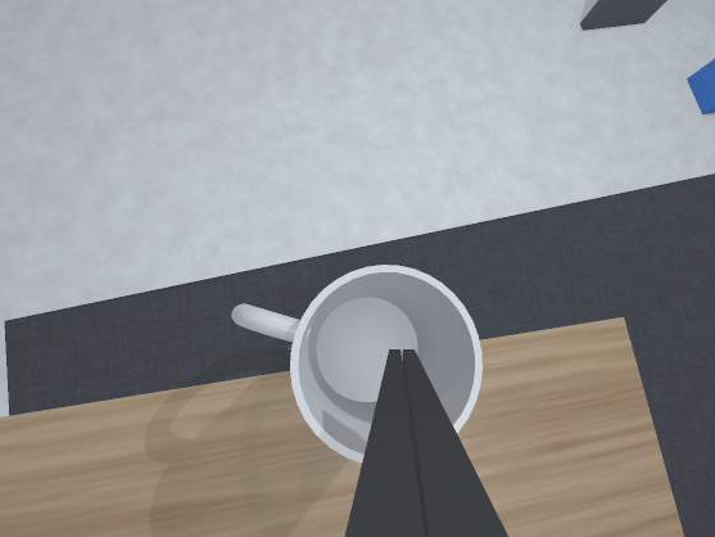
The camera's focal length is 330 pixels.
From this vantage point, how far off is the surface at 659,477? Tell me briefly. The depth is 21.9 centimetres.
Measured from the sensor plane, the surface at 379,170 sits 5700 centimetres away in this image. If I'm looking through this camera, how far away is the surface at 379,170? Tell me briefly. It looks closer to 108 centimetres, so I'd double-check that 5700 centimetres.
